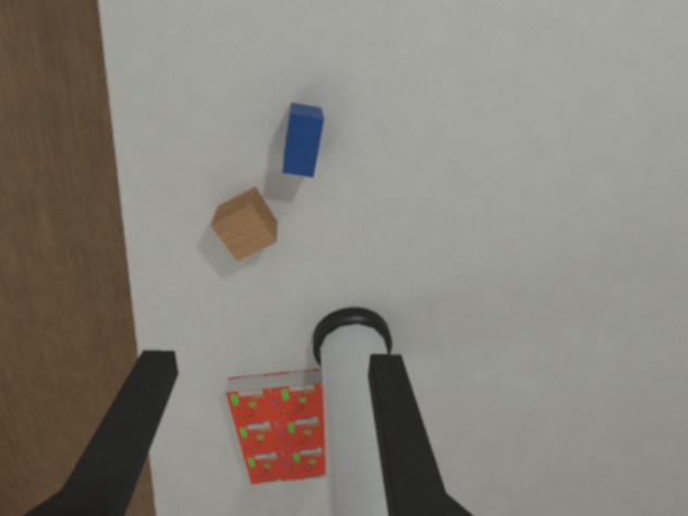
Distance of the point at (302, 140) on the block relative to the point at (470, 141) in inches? Around 6.2 inches, point to point.
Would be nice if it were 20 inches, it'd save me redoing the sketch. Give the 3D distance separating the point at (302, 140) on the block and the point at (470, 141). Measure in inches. About 6.2 inches.
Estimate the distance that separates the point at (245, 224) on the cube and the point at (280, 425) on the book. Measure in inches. roughly 11.3 inches
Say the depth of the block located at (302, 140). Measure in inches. Somewhere near 13.6 inches.
